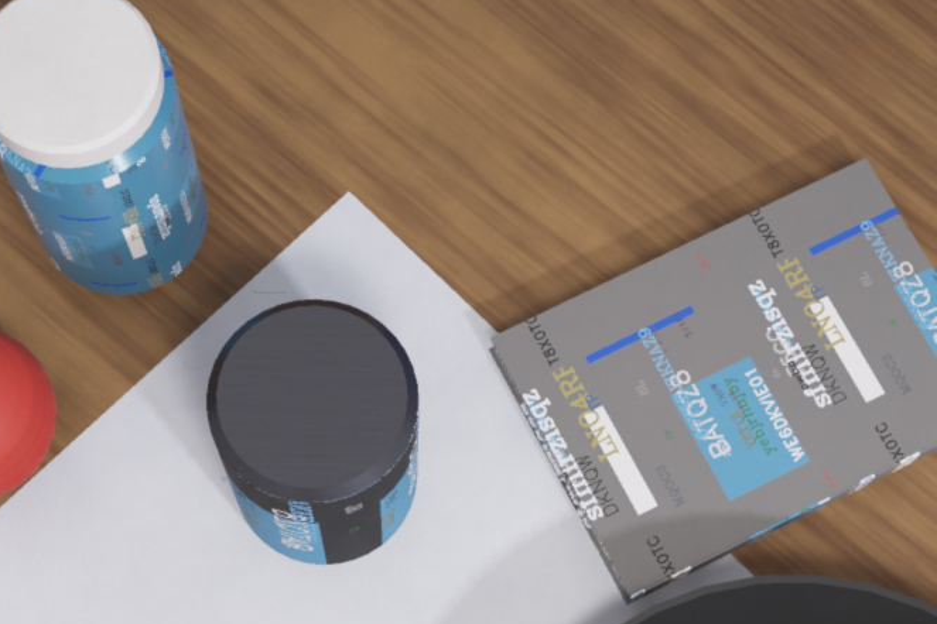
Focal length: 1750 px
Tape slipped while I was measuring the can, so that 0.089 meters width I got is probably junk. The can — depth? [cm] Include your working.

Actual size ≈ 7.1 cm
Edges: (211, 432), (417, 432)
Apparent size = 417 - 211 = 206 px
Depth = focal length * actual size / apparent size = 1750 * 7.1 / 206 = 60.3 cm
